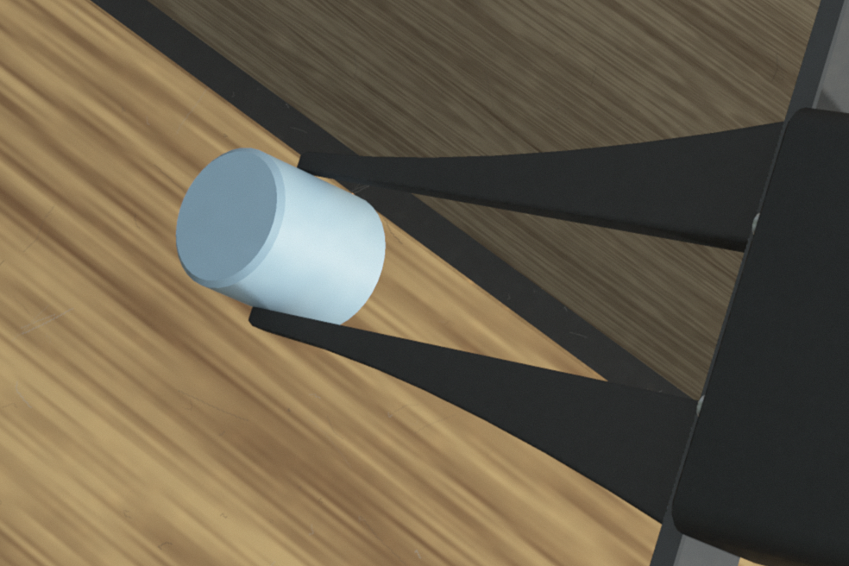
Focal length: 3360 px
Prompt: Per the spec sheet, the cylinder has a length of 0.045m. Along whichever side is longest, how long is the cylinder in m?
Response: 0.045m

